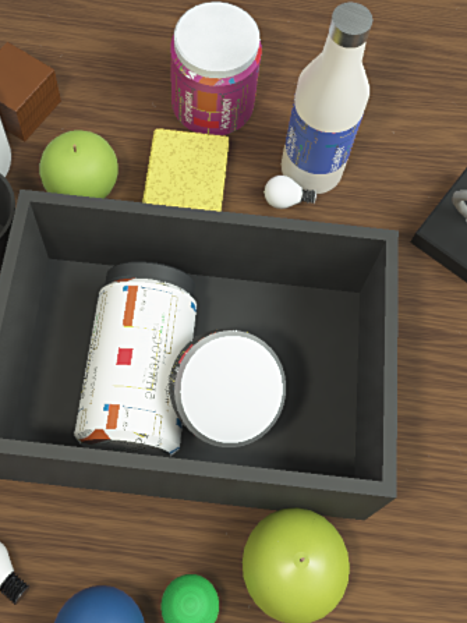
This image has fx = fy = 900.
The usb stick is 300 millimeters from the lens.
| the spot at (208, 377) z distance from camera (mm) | 678 |
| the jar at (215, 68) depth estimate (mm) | 757 |
